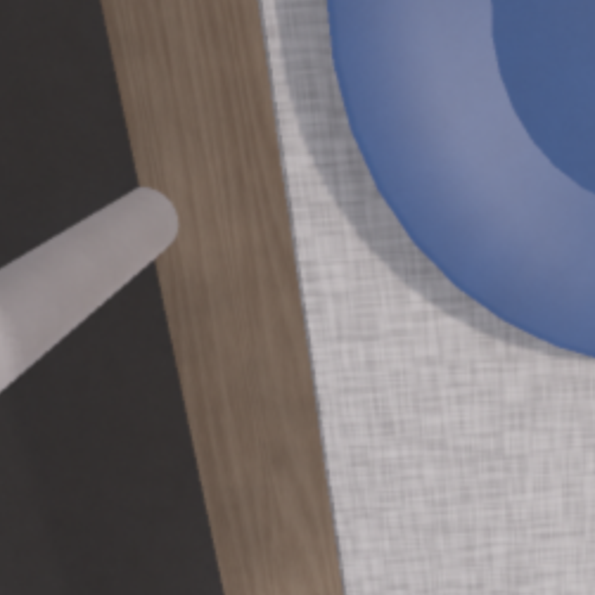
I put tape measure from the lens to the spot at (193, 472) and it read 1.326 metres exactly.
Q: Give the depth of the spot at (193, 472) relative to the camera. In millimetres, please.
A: 1326 mm
